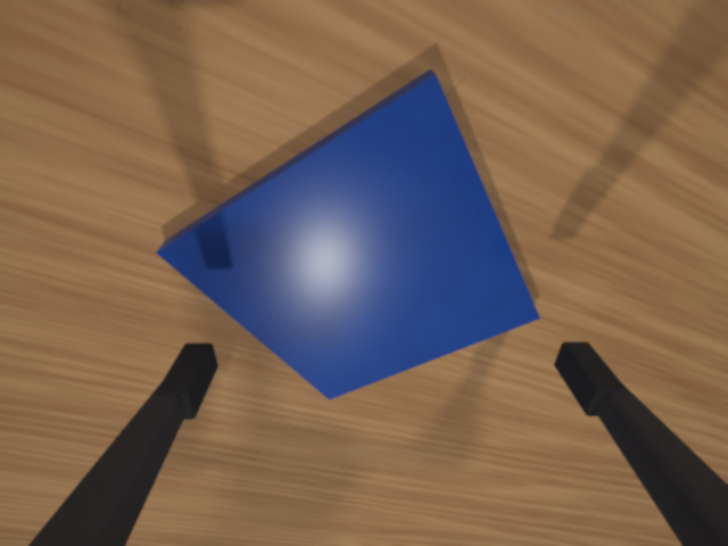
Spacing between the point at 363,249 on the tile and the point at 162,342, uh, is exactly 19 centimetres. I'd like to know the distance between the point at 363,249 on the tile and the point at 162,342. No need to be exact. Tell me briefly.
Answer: From the point at 363,249 on the tile to the point at 162,342 it is 19 centimetres.
